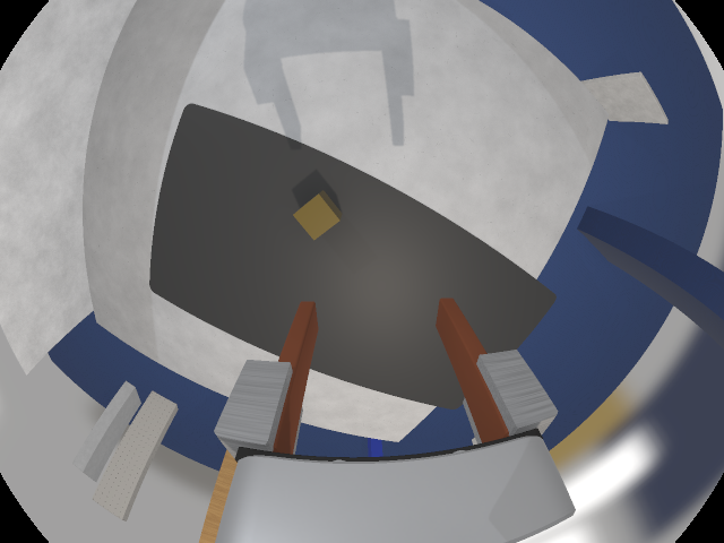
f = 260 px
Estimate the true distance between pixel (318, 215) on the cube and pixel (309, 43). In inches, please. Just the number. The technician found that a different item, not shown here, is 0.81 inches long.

8.2

